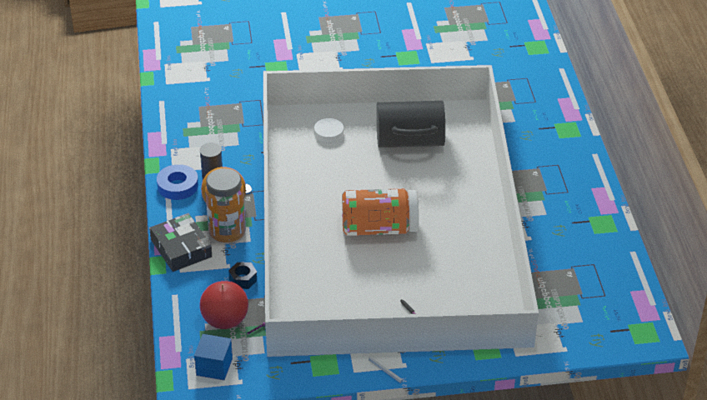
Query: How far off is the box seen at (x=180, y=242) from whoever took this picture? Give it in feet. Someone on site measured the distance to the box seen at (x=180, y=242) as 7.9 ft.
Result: 7.9
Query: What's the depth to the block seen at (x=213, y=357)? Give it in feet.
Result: 7.2
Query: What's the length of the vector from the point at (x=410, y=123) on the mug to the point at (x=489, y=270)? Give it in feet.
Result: 1
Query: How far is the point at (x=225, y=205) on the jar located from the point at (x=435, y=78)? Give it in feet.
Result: 1.7
